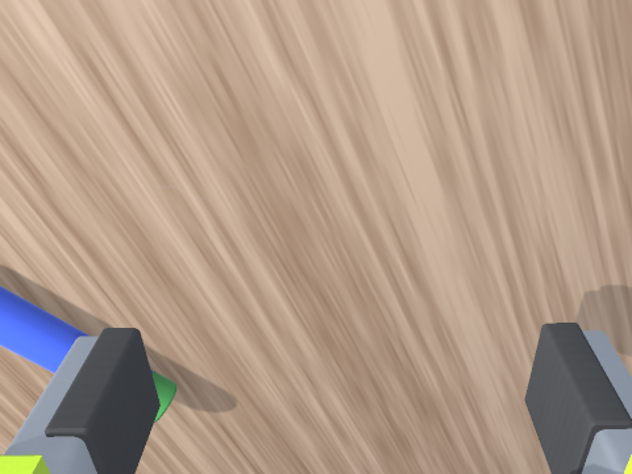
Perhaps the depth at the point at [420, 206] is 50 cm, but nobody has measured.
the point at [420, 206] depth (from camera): 18.5 cm
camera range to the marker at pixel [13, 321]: 20.5 cm
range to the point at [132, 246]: 20.2 cm
